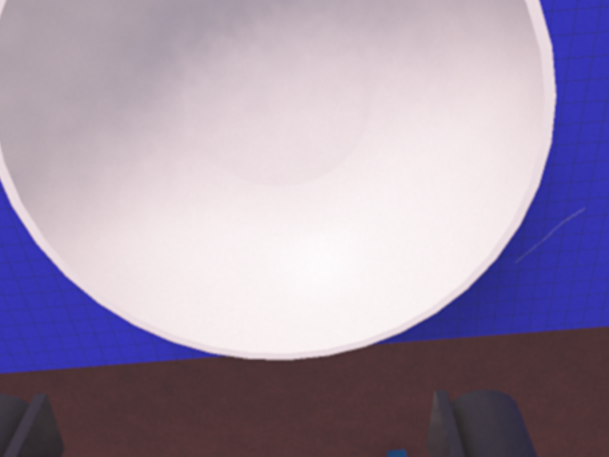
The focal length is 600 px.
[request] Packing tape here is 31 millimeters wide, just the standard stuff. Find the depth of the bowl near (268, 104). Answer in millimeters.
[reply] About 214 millimeters
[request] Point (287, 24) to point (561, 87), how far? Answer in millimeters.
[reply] About 101 millimeters
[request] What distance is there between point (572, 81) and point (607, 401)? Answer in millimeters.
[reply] About 1387 millimeters
